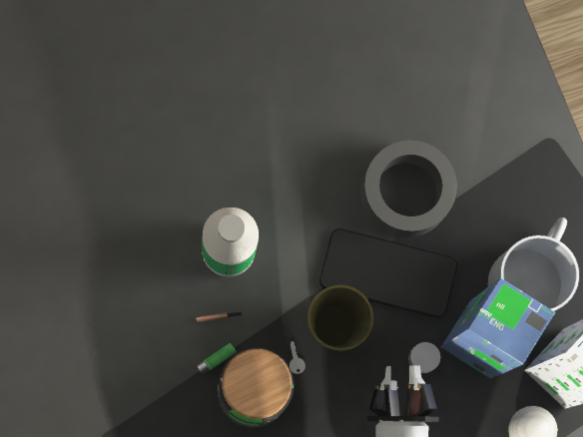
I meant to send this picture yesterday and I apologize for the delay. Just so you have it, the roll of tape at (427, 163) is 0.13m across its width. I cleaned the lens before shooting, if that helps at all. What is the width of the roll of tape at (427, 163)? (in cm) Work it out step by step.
Actual size = 13.0 cm (given)
There's nothing to calculate: the width is 13.0 cm.
